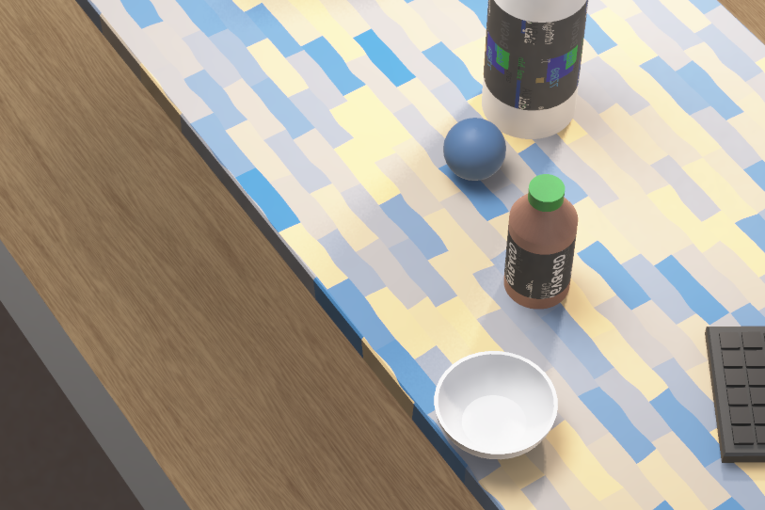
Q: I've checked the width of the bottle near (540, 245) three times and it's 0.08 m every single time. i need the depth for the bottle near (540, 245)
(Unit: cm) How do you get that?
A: Actual span = 8.0 cm, as given
Edges: (508, 238), (574, 245)
Span in pixels = sqrt((574 - 508)**2 + (245 - 238)**2) = 66 px
Focal length ~ 2140 px
Depth = focal length * actual span / span in pixels = 2140 * 8.0 / 66 = 259.4 cm
